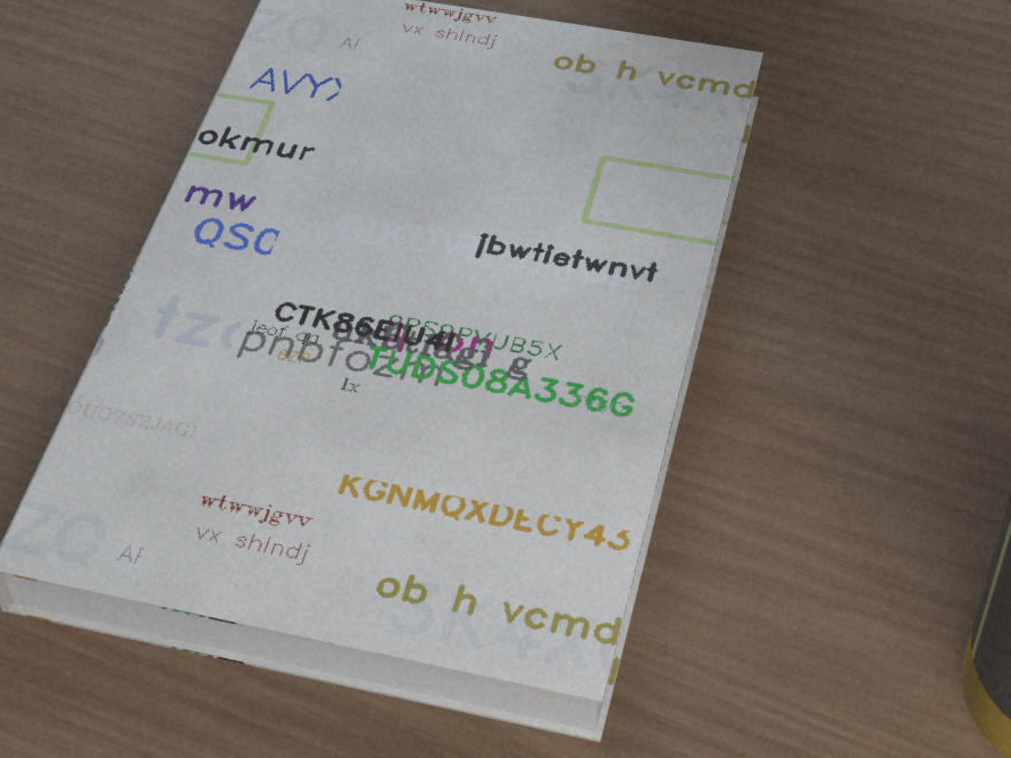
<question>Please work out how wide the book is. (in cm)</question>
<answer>15.1</answer>
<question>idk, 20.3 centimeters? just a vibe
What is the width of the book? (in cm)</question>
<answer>15.1</answer>
